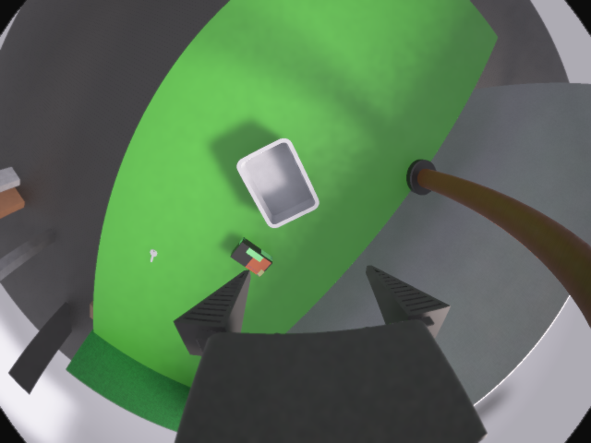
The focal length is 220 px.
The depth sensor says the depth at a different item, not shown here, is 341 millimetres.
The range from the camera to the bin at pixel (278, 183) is 452 millimetres.
